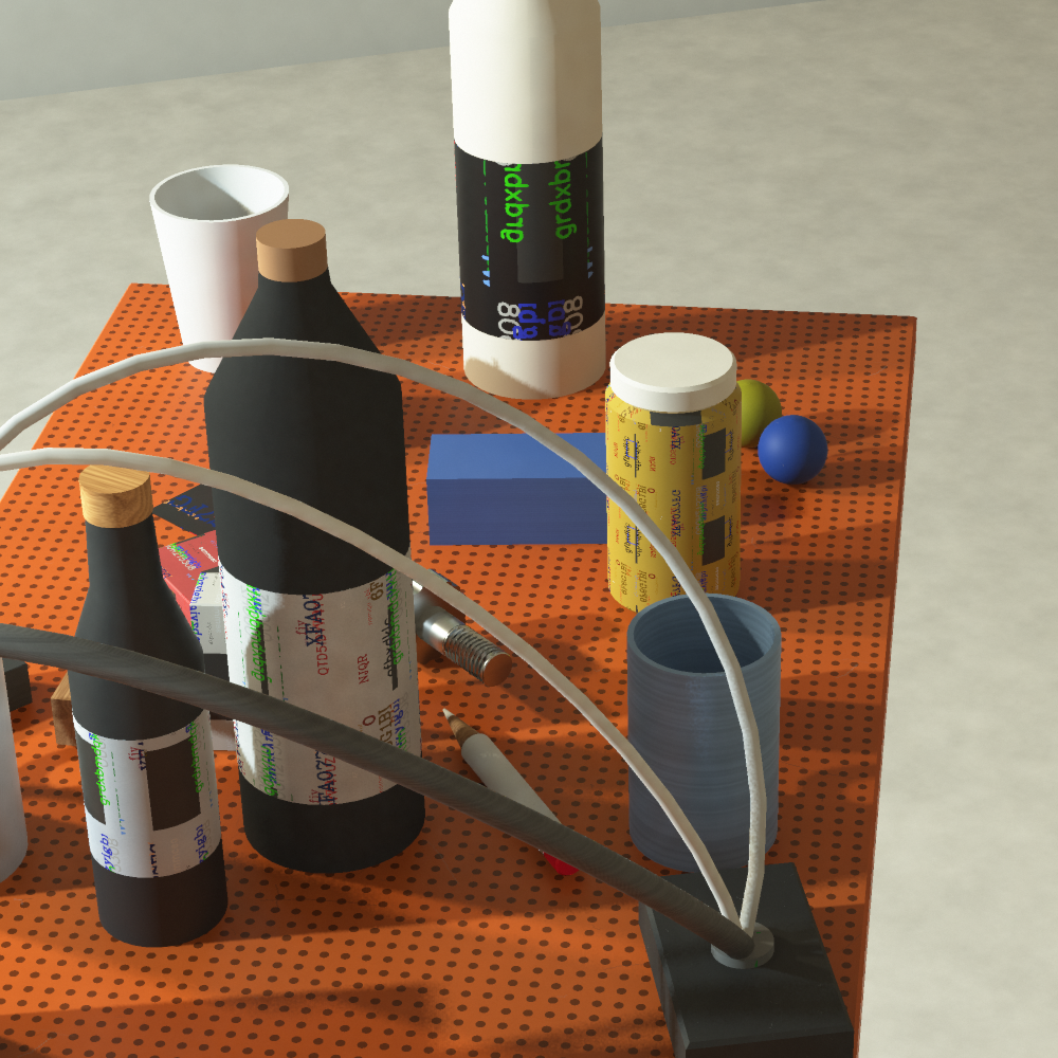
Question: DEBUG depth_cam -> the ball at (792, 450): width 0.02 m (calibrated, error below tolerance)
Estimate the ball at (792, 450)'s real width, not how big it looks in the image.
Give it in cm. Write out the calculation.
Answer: Physical span = 2.0 cm (from the question)
So the width is 2.0 cm.
